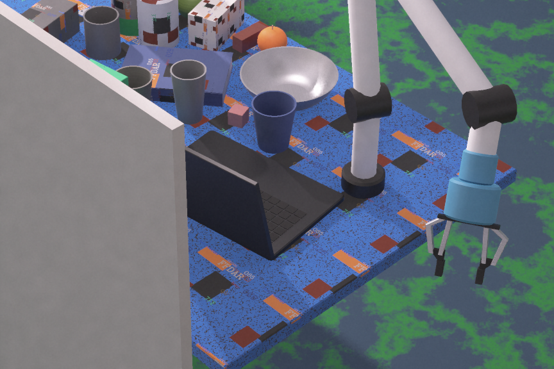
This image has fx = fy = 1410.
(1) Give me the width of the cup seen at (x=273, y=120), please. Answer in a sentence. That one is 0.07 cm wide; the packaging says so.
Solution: About 0.07 m, going by the photo. Is 0.07 cm a typo?
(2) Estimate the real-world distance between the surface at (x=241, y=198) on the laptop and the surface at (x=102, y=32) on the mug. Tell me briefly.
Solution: 0.66 m
